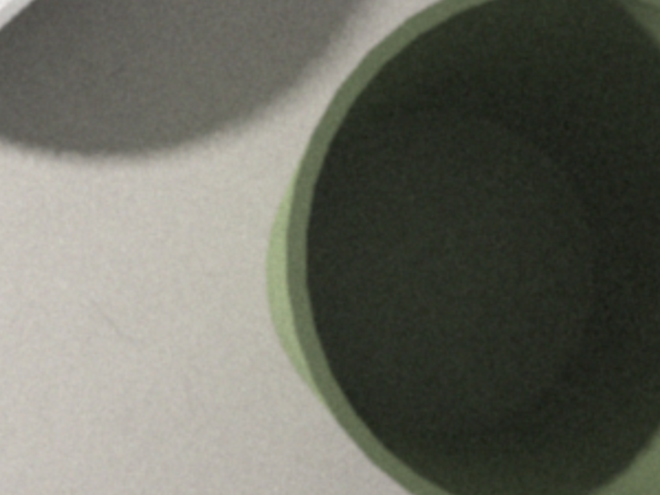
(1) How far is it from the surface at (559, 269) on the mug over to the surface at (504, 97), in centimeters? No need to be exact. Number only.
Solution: 5
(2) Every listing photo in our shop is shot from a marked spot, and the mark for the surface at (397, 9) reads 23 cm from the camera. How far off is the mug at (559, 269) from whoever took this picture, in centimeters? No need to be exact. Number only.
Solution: 23
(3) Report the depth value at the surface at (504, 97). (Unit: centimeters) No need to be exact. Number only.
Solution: 21
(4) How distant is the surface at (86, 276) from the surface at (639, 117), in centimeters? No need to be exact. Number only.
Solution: 14
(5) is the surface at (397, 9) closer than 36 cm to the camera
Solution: Yes
